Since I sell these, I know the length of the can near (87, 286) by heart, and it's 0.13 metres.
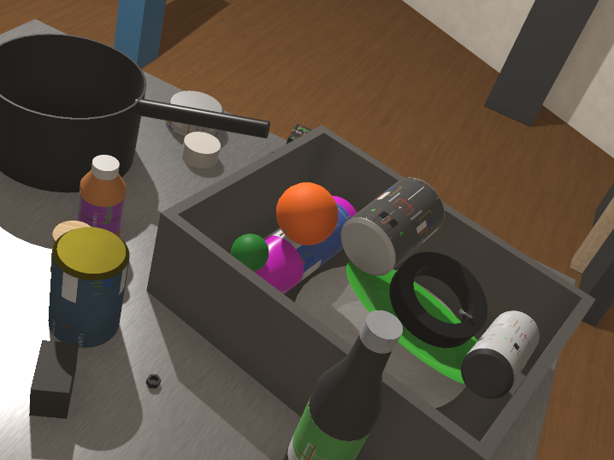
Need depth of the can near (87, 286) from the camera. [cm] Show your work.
Actual span = 13.0 cm (from the question)
Edges: (84, 347), (92, 227)
Apparent span = sqrt((92 - 84)**2 + (347 - 227)**2) = 120 px
Focal length ~ 750 px
Depth = focal length * actual span / apparent span = 750 * 13.0 / 120 = 81.2 cm
